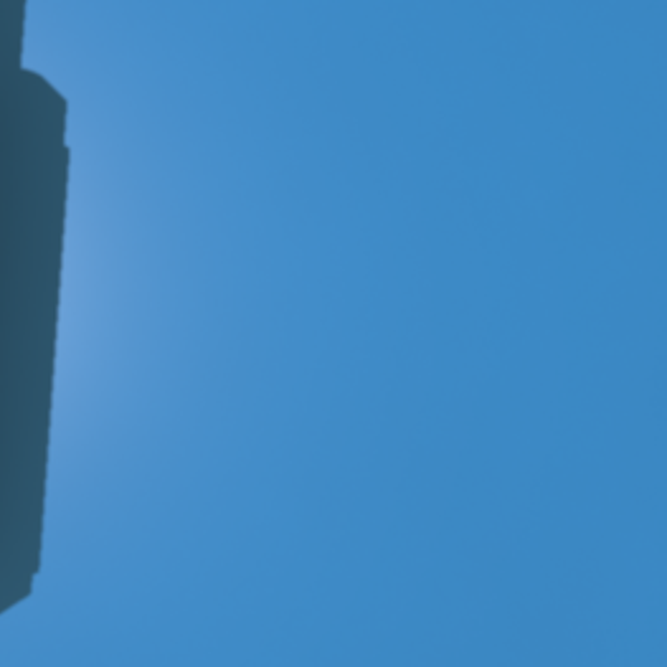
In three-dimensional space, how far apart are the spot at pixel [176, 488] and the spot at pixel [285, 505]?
1.5cm or so.
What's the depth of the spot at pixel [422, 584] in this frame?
15.7cm or so.
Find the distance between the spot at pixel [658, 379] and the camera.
Roughly 16.1cm from the viewpoint.
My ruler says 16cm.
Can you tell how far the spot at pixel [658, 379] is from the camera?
According to the information above, 16cm.
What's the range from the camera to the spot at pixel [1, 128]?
The depth is 17.1cm.
